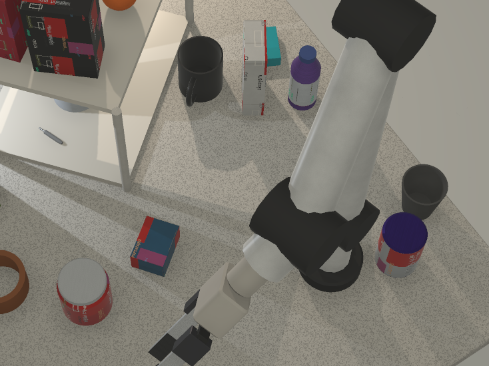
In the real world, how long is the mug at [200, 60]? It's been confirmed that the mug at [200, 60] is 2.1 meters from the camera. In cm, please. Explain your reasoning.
Depth ~ 210.0 cm (given)
Endpoints: (200, 36), (200, 102)
Size in pixels = 102 - 36 = 66 px
Focal length ~ 1180 px
True size = depth * size in pixels / focal length = 210.0 * 66 / 1180 = 11.7 cm
